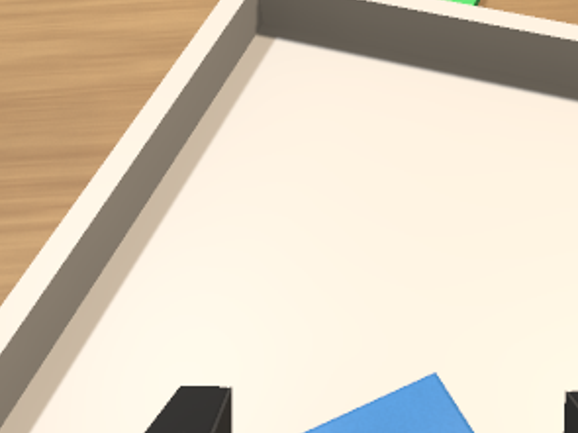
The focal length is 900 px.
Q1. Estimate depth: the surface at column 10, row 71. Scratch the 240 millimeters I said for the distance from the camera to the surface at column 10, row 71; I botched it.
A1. 320 millimeters

